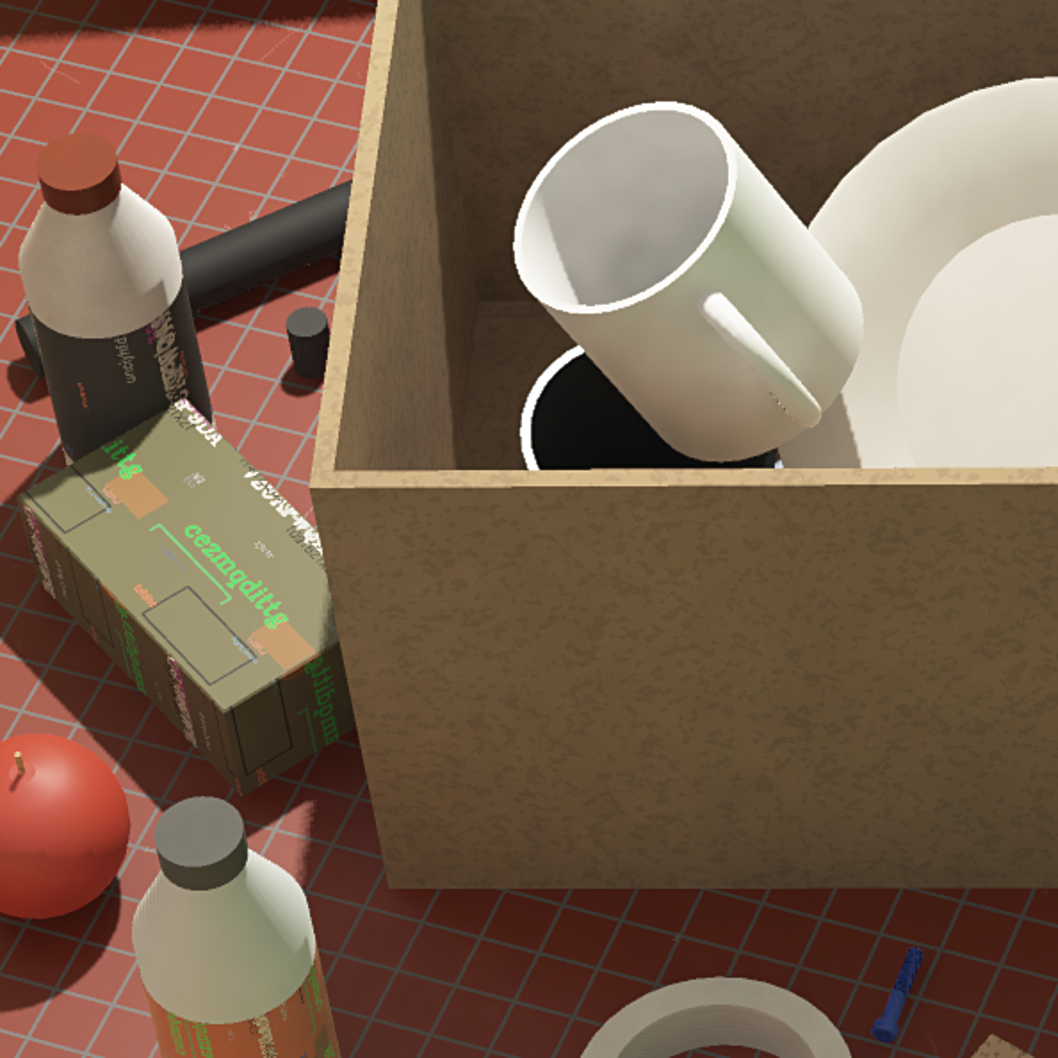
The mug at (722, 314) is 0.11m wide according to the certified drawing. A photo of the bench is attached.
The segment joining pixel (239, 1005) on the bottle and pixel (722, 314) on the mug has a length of 0.37m.
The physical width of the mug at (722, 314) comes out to 0.11m.
